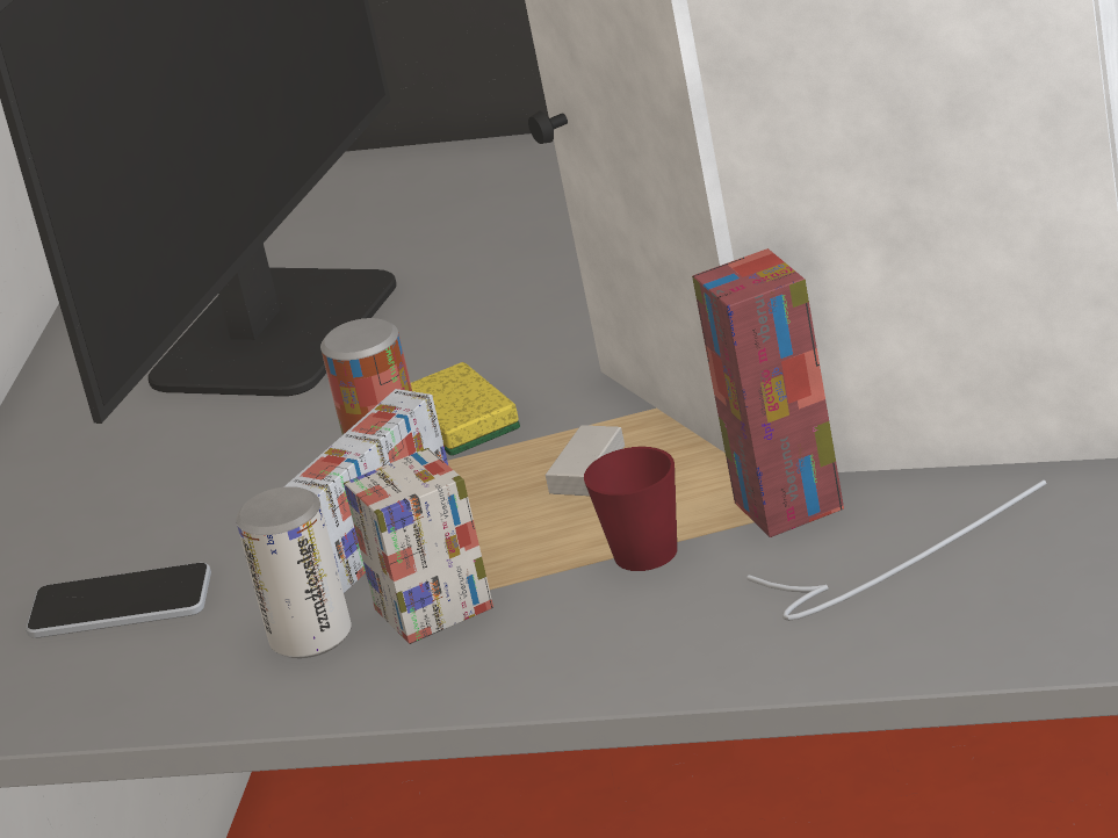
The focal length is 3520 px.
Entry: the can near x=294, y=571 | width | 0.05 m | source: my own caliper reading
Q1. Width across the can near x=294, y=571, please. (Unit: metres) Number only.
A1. 0.05

